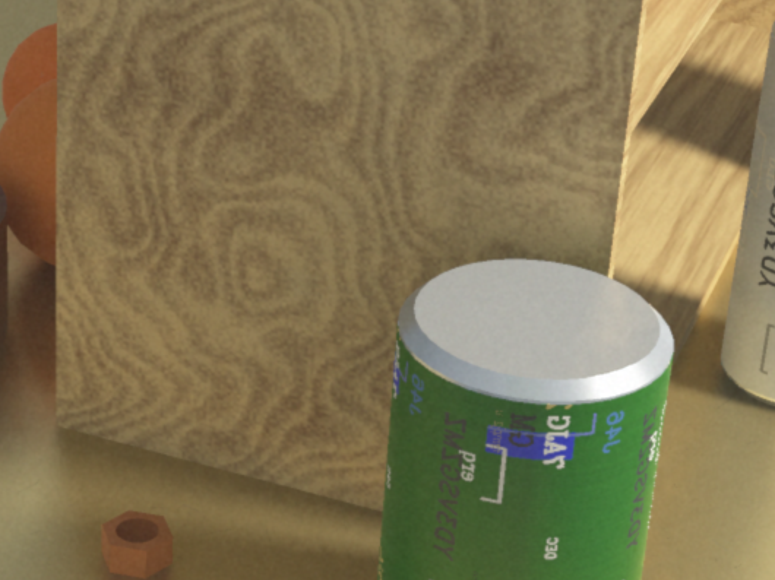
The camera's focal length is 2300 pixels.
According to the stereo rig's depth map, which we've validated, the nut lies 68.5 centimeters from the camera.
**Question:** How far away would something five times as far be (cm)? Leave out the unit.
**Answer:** 342.5

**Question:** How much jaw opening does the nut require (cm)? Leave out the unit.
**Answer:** 2

